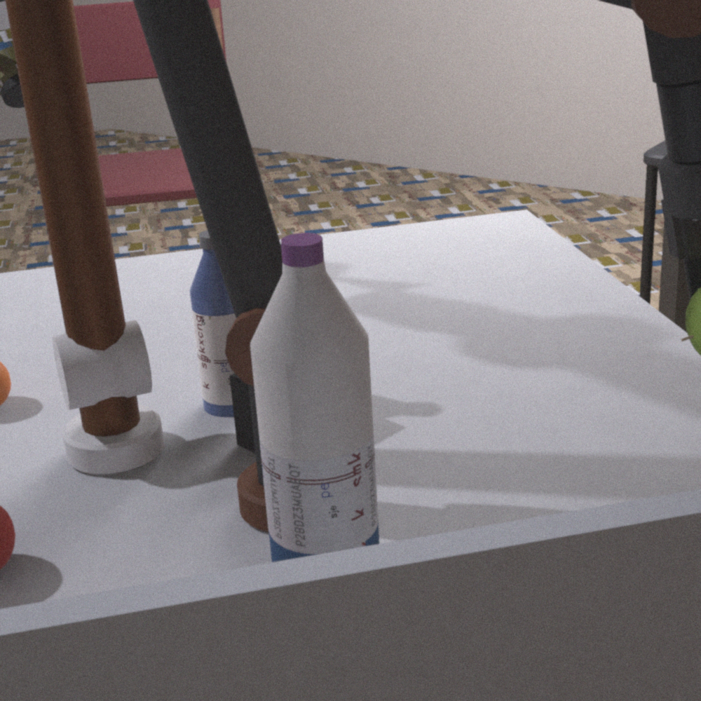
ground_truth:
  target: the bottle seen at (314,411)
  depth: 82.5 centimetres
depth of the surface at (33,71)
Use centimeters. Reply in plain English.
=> Depth: 103.6 centimetres.
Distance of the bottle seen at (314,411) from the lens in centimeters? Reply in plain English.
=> It's 82.5 centimetres.
